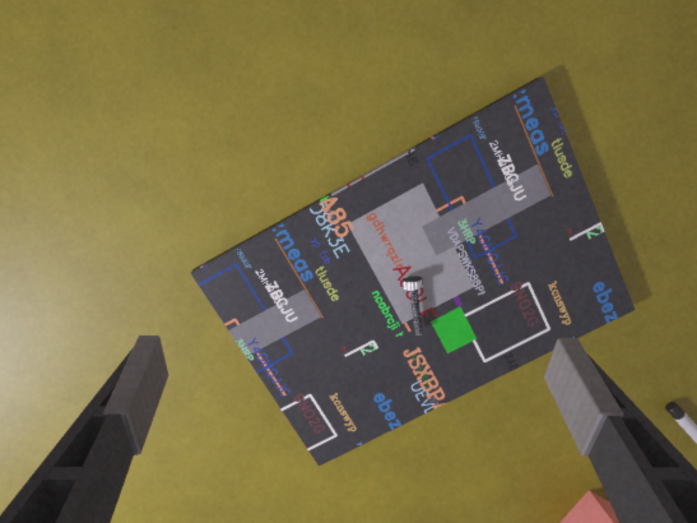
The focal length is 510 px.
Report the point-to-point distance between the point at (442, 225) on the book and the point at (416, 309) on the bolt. roughly 0.052 metres
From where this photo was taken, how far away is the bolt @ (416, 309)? roughly 0.3 metres
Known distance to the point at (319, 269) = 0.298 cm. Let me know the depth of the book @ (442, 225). roughly 0.296 metres
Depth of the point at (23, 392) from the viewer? roughly 0.316 metres
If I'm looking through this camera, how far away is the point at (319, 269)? About 0.298 metres, going by the photo. Is 0.298 cm a typo?
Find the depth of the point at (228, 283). roughly 0.296 metres
